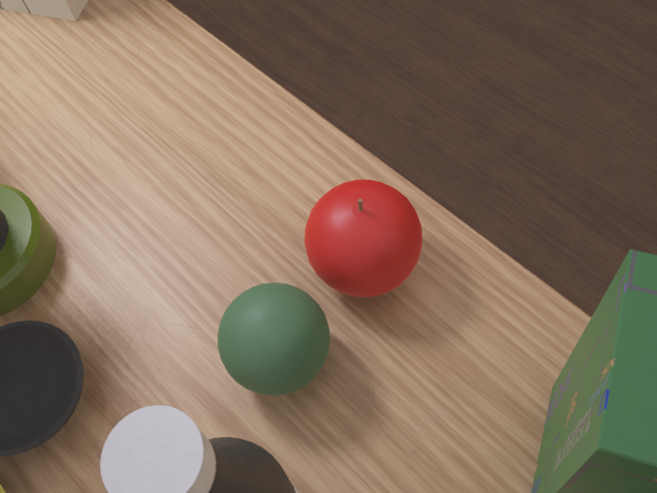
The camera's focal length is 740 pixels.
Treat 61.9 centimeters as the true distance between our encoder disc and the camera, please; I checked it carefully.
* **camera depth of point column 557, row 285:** 115.5 centimeters
